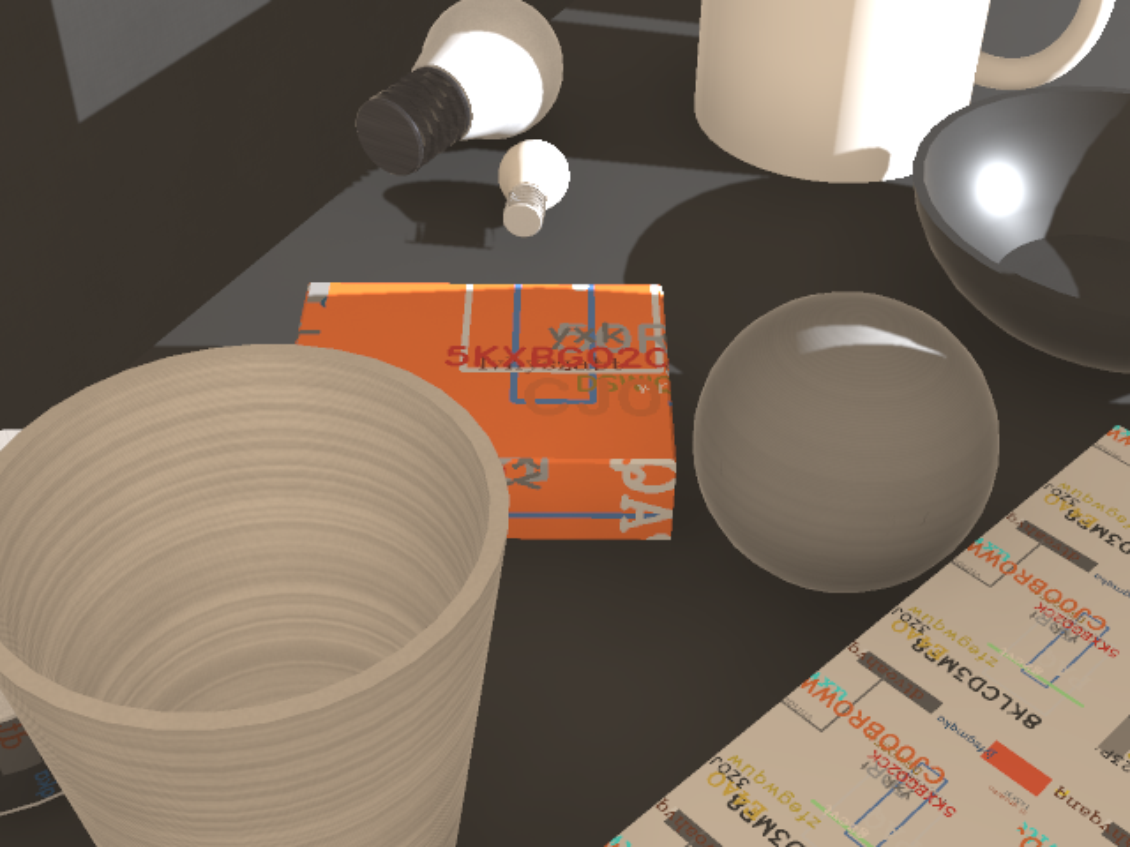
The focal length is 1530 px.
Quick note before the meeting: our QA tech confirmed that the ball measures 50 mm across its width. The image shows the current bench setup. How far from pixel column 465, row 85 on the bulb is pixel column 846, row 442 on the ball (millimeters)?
164mm
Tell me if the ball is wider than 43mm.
Yes
